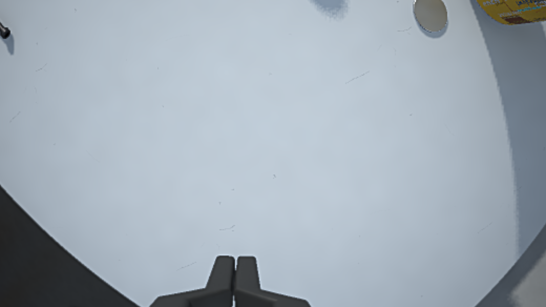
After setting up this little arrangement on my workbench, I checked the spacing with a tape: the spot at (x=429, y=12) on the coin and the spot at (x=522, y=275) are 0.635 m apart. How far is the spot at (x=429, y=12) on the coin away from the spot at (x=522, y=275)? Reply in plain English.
The vector from the spot at (x=429, y=12) on the coin to the spot at (x=522, y=275) has a length of 0.635 m.
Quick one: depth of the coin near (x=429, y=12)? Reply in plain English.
The camera depth at the coin near (x=429, y=12) is 0.187 m.
